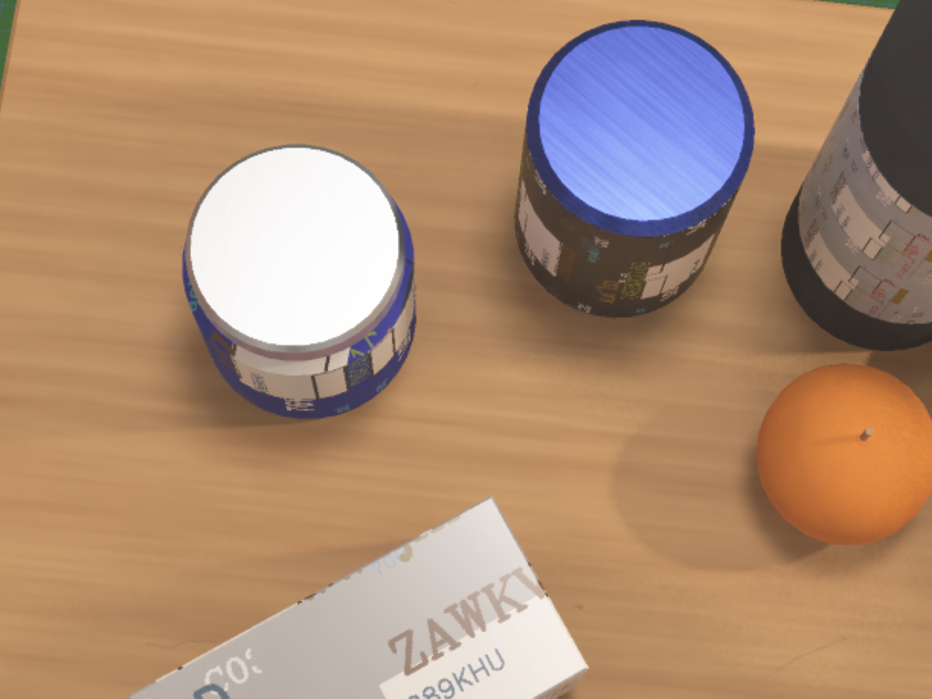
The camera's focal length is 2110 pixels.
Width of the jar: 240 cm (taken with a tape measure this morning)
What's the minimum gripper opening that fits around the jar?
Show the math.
240 cm can't be right, so I'll go by the picture.
Depth: about 67.7 cm
Edge pixels: (185, 285), (414, 278)
Size in pixels = sqrt((414 - 185)^2 + (285 - 278)^2) = 229 px
Real size = depth * size in pixels / focal length = 67.7 * 229 / 2110 = 7.3 cm
